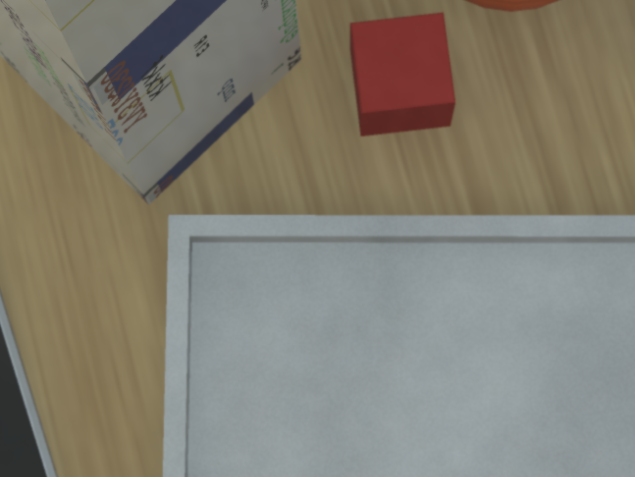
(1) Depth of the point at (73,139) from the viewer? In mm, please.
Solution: The point at (73,139) sits about 500mm away.
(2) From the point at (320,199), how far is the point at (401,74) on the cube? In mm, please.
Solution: Roughly 45mm.
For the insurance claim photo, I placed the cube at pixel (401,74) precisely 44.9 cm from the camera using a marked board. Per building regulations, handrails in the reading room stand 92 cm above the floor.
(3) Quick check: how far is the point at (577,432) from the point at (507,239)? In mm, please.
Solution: Straight line: 52mm.
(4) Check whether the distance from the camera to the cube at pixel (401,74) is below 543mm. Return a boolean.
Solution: true
